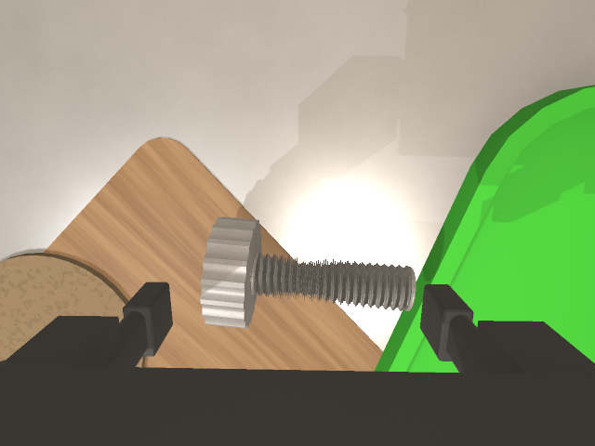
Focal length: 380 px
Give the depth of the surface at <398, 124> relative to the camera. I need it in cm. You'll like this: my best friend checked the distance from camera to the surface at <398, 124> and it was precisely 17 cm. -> 17
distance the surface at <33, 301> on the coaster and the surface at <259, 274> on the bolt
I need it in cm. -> 14
